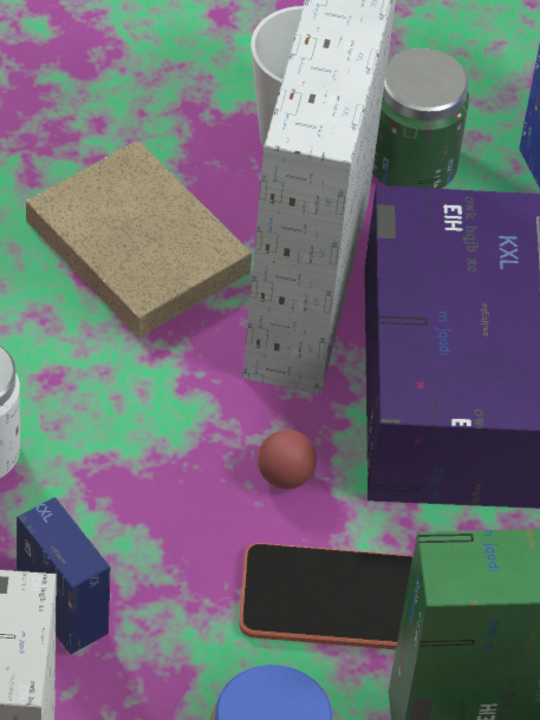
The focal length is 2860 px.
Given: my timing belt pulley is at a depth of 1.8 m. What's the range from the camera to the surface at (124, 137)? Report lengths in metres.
2.27 metres
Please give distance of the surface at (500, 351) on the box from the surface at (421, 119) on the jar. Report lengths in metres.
0.23 metres
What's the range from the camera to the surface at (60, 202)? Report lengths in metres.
2.19 metres
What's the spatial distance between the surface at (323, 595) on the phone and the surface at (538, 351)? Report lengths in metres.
0.23 metres
